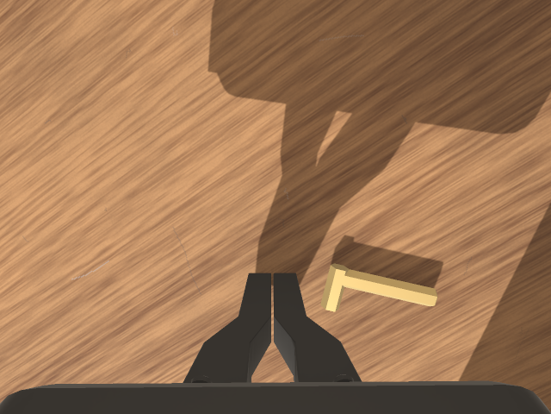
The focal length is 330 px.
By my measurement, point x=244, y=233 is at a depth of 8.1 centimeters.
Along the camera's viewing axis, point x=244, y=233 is 8.1 centimeters out.
